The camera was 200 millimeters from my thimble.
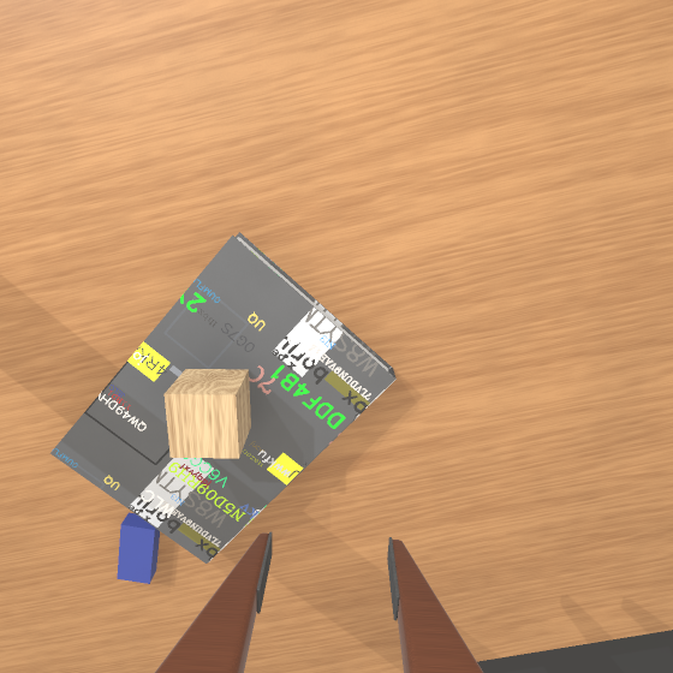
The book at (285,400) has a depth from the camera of 274 millimeters.
